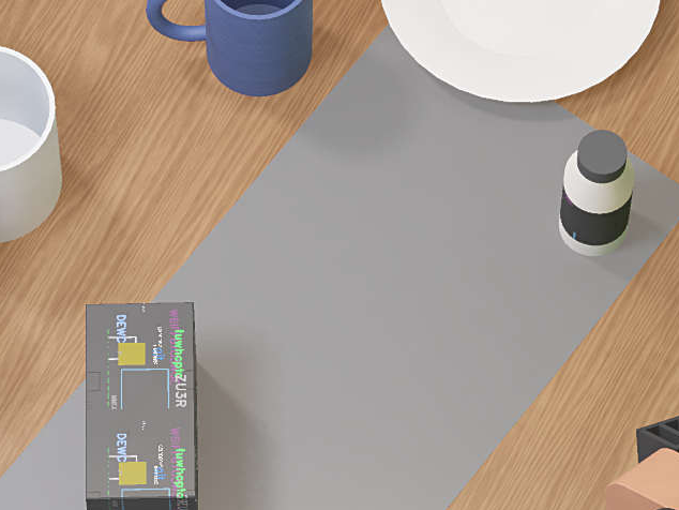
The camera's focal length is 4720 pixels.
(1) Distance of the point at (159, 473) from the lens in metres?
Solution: 2.77 meters
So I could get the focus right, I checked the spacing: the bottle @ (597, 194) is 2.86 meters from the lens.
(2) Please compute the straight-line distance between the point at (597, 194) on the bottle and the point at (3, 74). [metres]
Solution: 0.37 meters
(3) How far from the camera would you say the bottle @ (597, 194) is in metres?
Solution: 2.86 meters
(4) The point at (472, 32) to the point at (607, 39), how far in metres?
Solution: 0.09 meters
